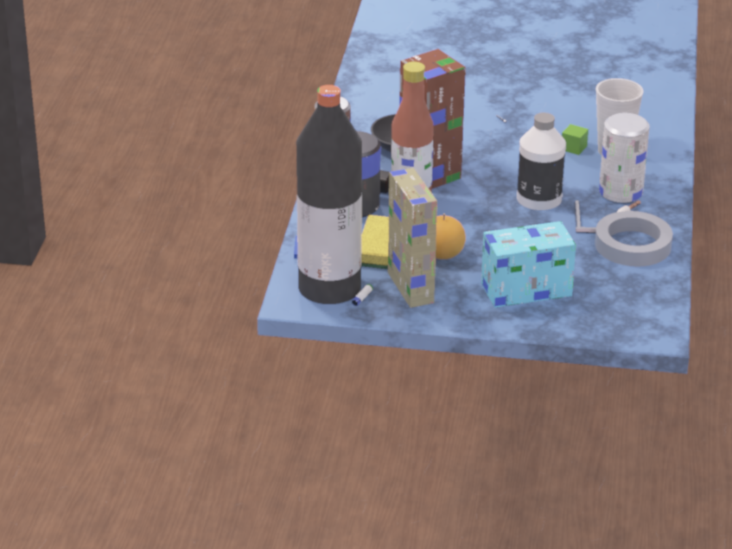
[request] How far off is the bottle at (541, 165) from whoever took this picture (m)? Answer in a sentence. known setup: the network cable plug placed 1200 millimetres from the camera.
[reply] Along the camera's viewing axis, the bottle at (541, 165) is 2.98 meters out.
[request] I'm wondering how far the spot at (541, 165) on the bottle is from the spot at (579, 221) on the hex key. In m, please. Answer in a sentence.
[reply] The segment joining the spot at (579, 221) on the hex key and the spot at (541, 165) on the bottle has a length of 0.1 meters.
